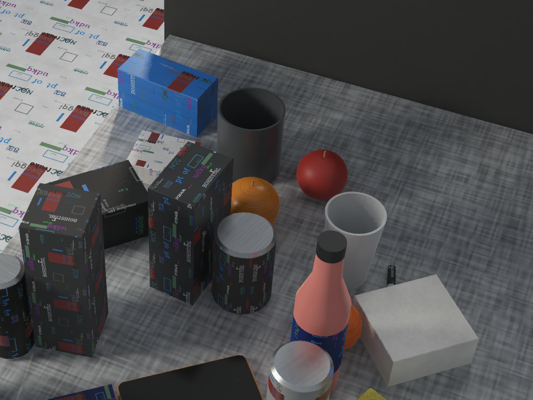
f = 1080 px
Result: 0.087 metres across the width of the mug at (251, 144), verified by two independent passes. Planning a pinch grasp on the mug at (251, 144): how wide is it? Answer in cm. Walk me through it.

Real size ≈ 8.7 cm (given)
No estimate is needed, so the answer is 8.7 cm.
